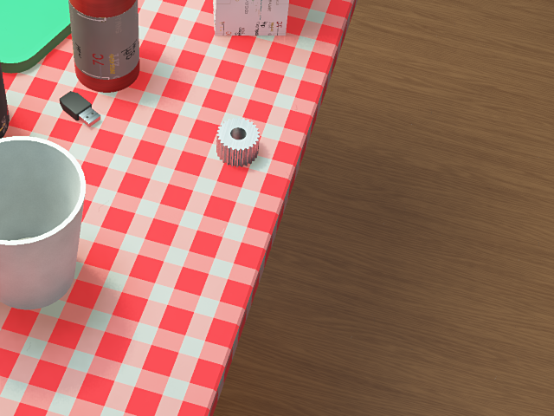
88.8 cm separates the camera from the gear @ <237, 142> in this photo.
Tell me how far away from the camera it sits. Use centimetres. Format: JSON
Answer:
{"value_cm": 88.8}
